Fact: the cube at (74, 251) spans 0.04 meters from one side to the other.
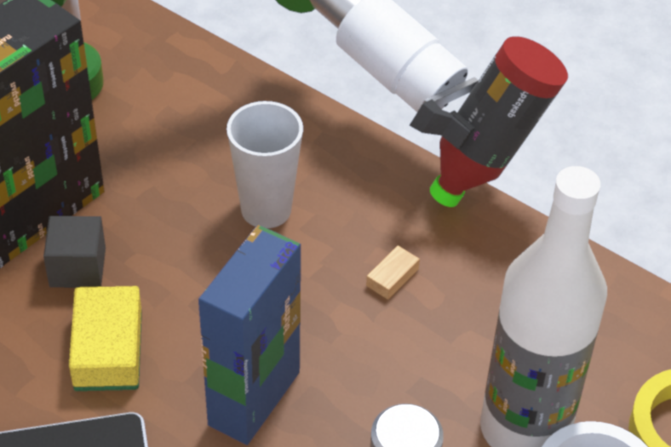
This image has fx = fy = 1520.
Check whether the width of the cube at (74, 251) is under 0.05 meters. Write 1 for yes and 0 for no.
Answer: 1
